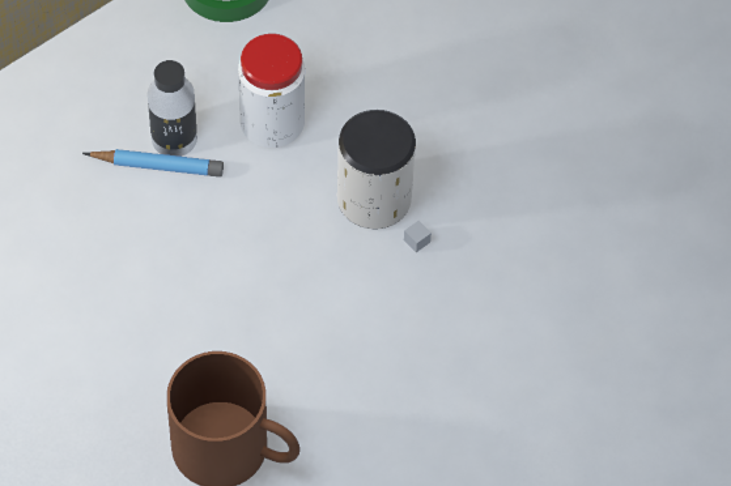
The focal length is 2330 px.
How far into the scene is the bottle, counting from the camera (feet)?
about 7 feet

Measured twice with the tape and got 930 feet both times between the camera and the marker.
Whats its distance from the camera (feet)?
I think there's been a mix-up: it looks like 8 feet, not 930 feet.

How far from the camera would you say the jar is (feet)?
about 7 feet

